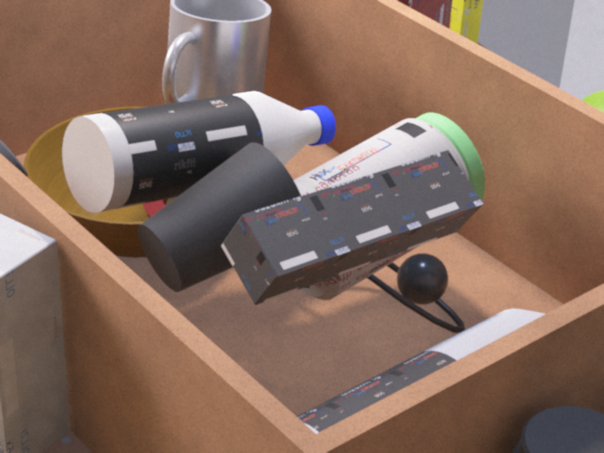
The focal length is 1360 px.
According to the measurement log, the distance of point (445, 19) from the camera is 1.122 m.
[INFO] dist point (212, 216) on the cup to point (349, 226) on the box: 0.077 m
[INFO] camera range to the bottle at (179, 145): 0.783 m
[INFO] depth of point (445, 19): 1.122 m
